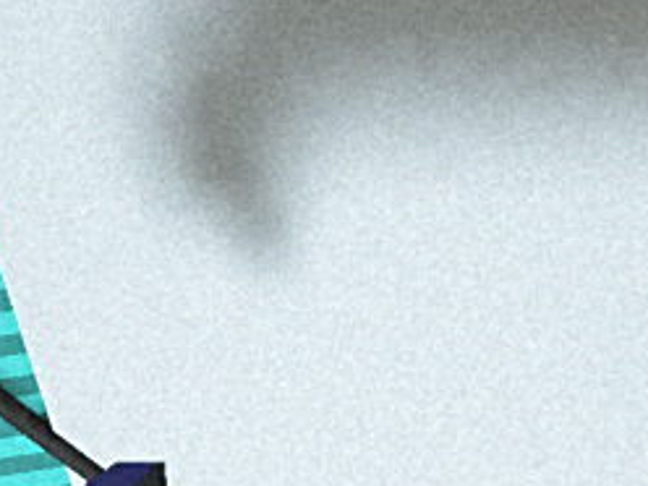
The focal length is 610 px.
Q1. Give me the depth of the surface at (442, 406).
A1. about 16.3 cm

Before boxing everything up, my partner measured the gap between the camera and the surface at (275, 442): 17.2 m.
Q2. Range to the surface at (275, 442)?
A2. Roughly 17.2 cm. The 17.2 m figure must have the wrong number or unit.

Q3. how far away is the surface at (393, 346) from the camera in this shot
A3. about 15.8 cm

